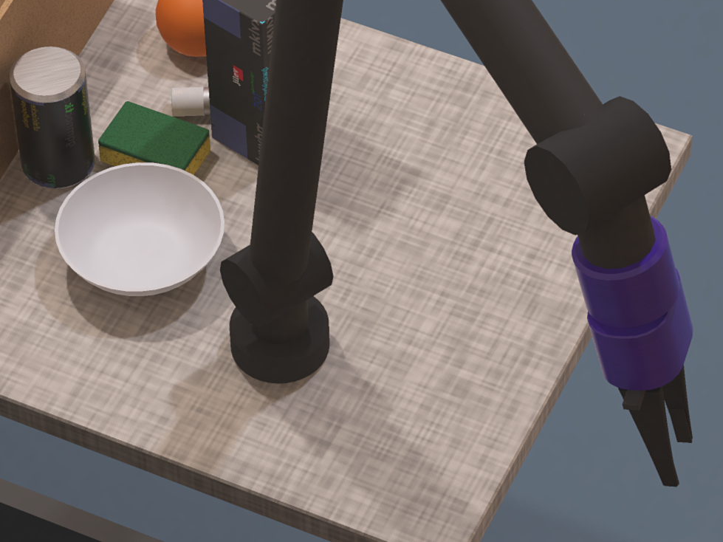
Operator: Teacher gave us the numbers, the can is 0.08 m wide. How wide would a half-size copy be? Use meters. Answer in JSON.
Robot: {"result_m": 0.04}
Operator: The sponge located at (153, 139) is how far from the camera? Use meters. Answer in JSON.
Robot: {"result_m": 3.64}
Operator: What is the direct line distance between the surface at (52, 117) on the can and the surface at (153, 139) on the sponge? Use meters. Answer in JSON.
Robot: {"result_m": 0.14}
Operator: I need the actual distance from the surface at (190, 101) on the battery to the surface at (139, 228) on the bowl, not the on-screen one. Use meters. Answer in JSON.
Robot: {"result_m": 0.17}
